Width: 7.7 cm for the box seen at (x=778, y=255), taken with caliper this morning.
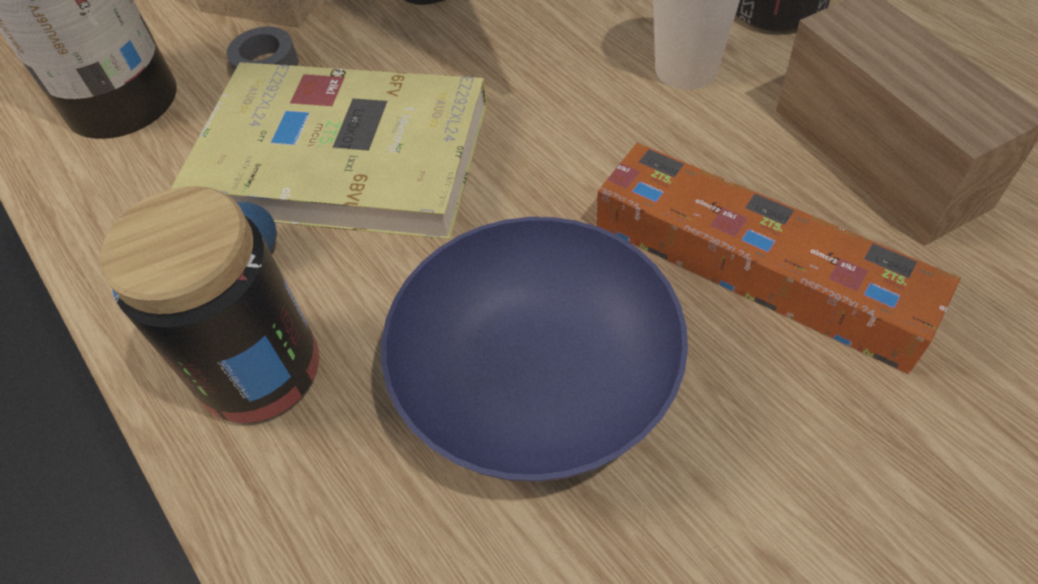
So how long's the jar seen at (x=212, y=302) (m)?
0.178 m
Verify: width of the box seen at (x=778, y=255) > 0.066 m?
Yes
